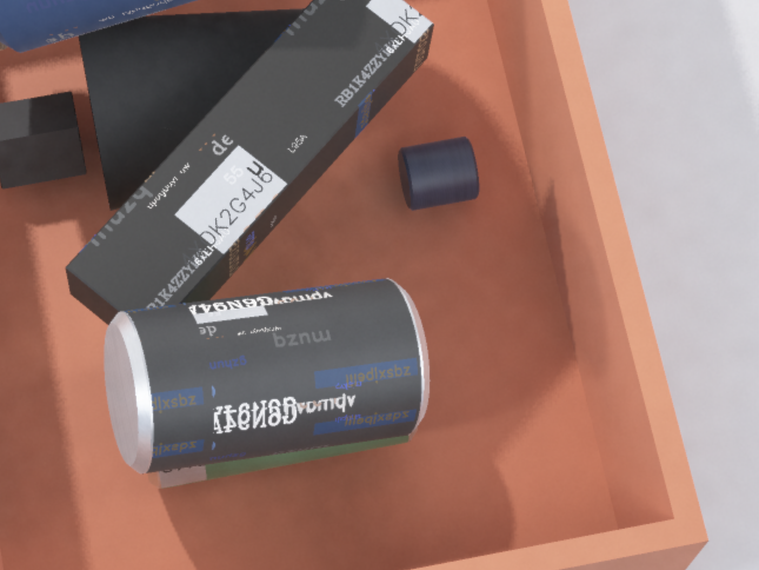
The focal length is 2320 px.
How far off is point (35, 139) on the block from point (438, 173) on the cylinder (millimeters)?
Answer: about 188 millimeters
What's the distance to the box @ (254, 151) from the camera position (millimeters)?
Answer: about 992 millimeters
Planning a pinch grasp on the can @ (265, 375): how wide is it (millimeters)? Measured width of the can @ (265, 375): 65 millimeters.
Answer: 65 millimeters
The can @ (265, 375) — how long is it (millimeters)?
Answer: about 131 millimeters
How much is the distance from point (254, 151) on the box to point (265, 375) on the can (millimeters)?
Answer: about 119 millimeters
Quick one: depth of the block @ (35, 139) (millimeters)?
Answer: about 1073 millimeters
